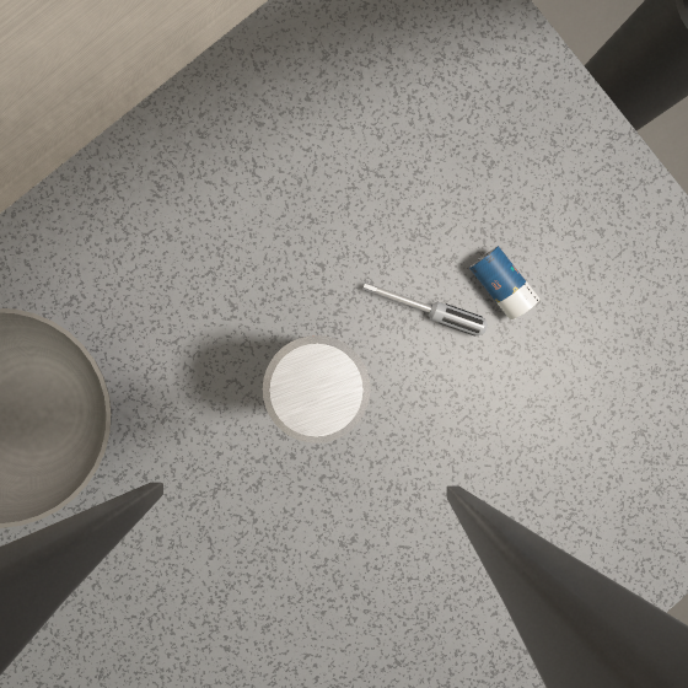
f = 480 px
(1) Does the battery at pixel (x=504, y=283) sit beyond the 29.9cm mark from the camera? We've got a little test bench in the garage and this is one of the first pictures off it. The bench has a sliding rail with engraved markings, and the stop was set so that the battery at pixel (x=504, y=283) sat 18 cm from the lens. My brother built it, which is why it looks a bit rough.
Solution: Nope.
